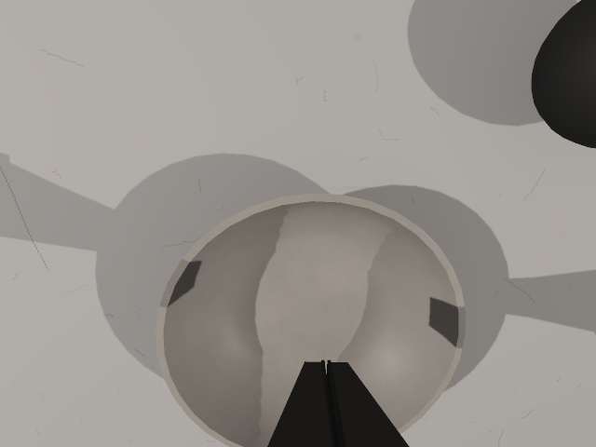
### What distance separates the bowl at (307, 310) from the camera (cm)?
17.8

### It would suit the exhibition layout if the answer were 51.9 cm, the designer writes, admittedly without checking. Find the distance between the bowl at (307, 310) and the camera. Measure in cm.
17.8

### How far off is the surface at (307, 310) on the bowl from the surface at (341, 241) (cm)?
4.1

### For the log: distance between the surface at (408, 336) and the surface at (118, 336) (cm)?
14.7

